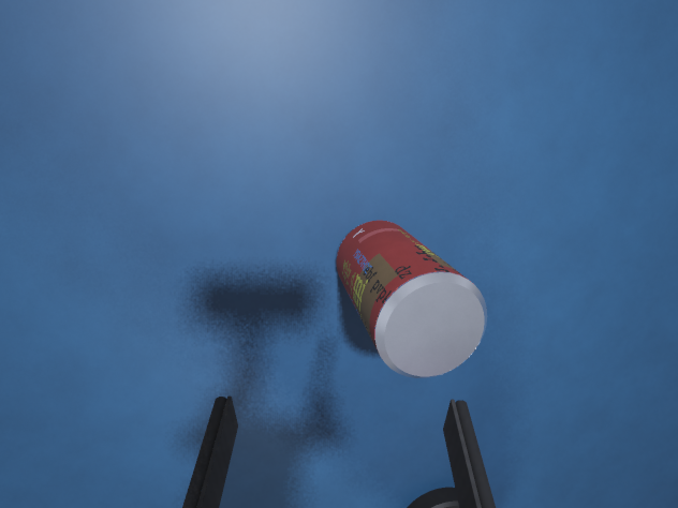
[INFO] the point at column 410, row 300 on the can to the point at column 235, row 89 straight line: 18 cm.
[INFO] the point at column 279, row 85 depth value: 28 cm.
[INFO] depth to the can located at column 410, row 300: 21 cm.
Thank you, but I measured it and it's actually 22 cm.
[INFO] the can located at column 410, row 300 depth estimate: 22 cm.
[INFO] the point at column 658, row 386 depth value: 47 cm.
